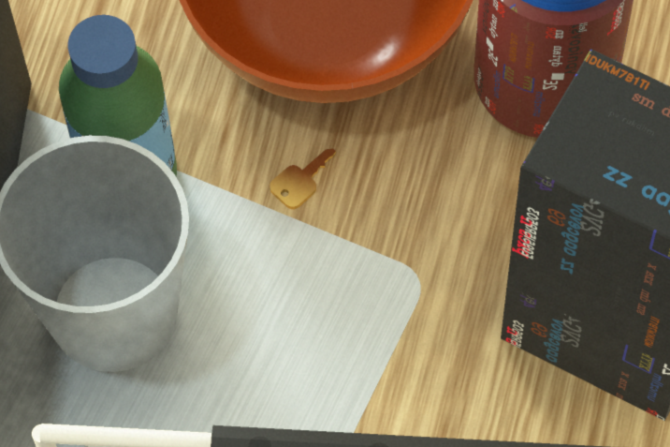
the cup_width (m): 0.086
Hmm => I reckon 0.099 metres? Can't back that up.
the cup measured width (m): 0.086
